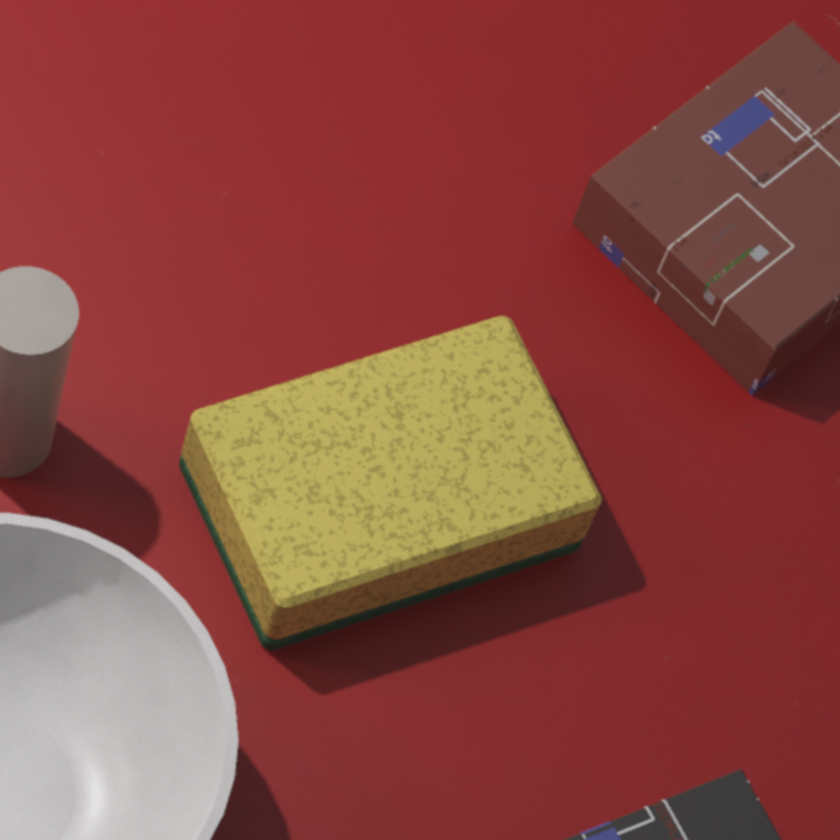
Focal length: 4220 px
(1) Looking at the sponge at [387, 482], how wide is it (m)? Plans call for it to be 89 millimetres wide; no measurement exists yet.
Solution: 0.068
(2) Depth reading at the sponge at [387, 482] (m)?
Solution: 1.141
